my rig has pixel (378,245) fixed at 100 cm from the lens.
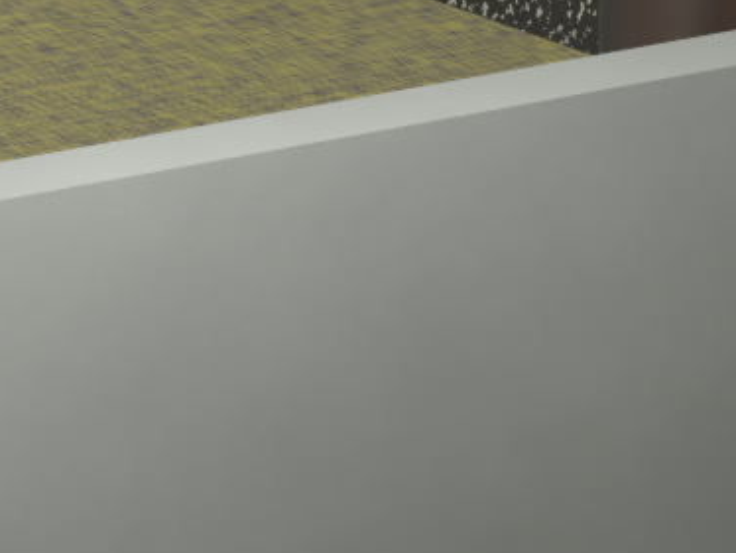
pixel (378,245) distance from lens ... 100 cm.
